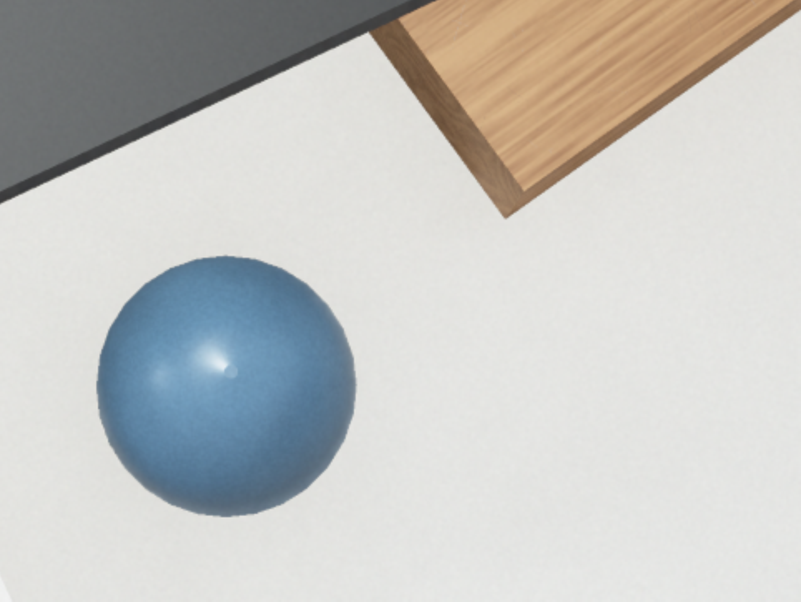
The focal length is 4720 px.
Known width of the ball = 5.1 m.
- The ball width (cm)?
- It looks closer to 5.1 cm, so I'd double-check that 5.1 m.
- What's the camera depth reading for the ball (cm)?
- ~91.4 cm.
